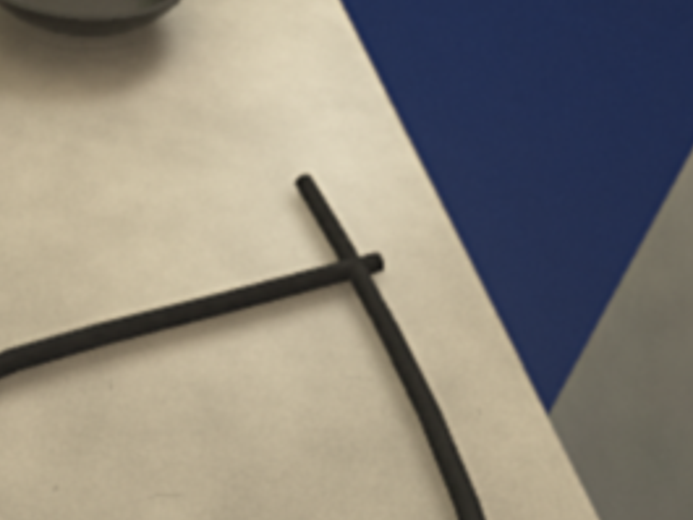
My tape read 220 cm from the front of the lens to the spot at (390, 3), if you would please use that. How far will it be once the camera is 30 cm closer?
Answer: 190 cm
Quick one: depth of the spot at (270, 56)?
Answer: 33.9 cm
